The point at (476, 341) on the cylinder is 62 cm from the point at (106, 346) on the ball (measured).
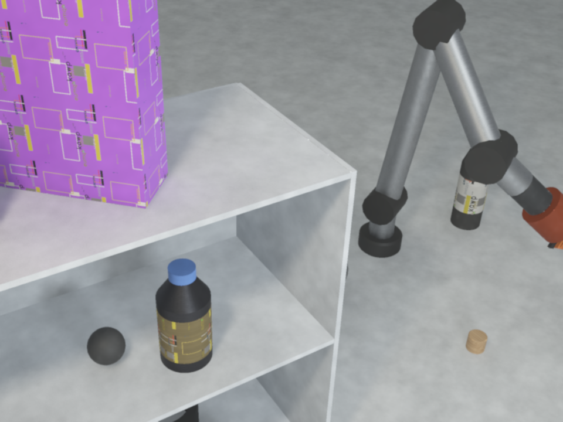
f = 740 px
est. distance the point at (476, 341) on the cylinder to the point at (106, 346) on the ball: 62 cm
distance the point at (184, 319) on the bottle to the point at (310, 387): 26.1 cm
